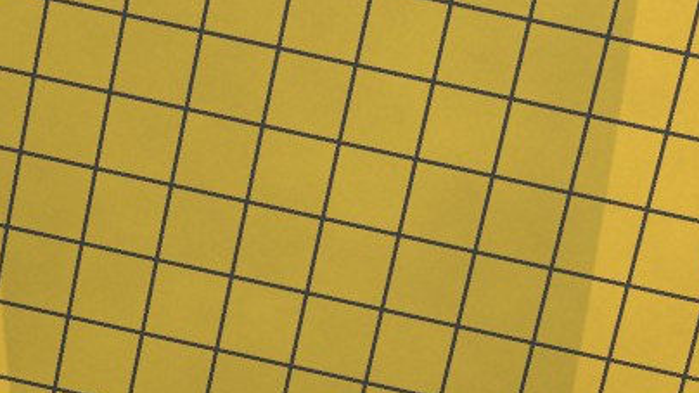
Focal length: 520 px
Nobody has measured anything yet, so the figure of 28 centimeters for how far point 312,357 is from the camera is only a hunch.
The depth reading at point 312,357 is 10.5 centimeters.
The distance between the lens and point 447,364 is 10.4 centimeters.
